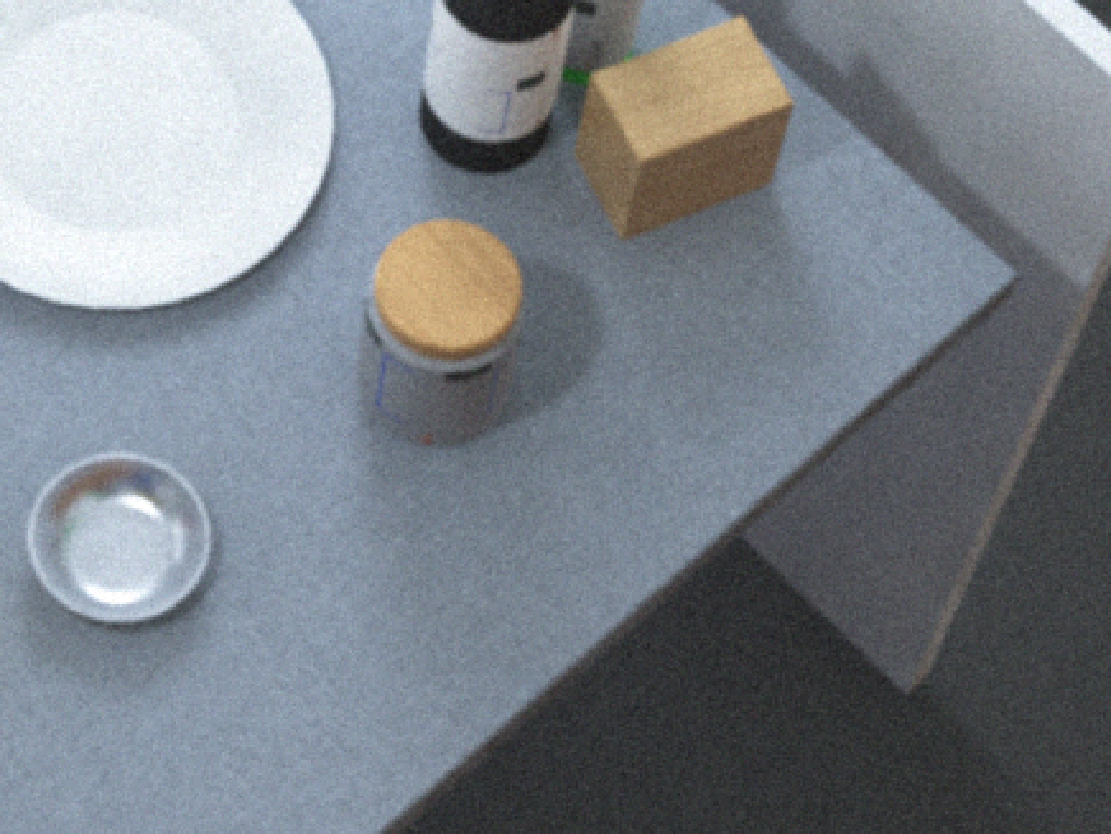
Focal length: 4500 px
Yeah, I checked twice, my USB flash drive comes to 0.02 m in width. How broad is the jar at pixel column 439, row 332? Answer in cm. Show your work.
Distance from the camera ≈ 242.0 cm
Endpoints: (364, 317), (517, 347)
Apparent size = sqrt((517 - 364)^2 + (347 - 317)^2) = 156 px
Actual size = distance from the camera * apparent size / focal length = 242.0 * 156 / 4500 = 8.4 cm
